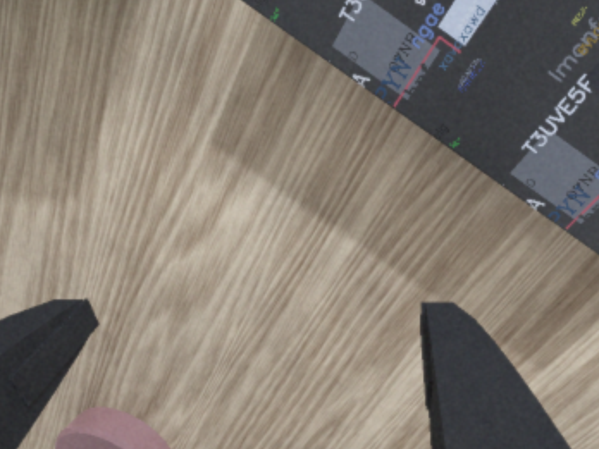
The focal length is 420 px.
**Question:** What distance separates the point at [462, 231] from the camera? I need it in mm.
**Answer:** 185 millimetres

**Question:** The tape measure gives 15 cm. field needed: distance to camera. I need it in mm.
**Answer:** 150 millimetres

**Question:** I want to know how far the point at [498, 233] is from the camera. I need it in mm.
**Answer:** 144 millimetres

